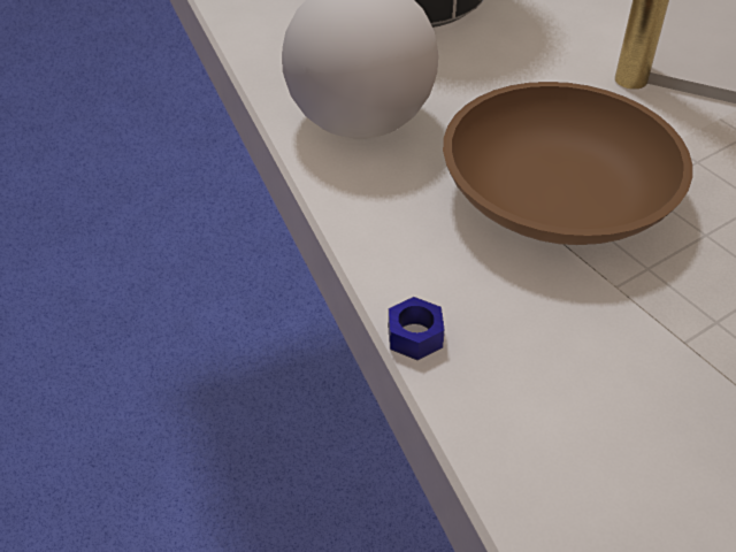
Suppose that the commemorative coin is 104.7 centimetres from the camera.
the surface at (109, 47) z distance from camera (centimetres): 157.6
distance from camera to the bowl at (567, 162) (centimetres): 33
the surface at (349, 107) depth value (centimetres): 31.4
